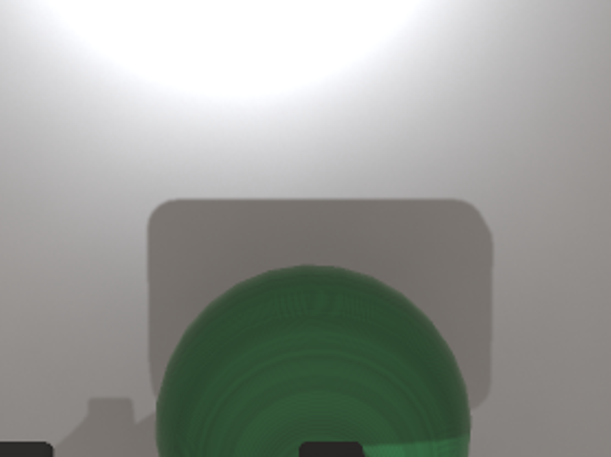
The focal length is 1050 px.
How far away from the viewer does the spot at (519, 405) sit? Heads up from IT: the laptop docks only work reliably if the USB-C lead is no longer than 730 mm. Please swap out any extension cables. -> 225 mm
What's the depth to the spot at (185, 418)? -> 176 mm
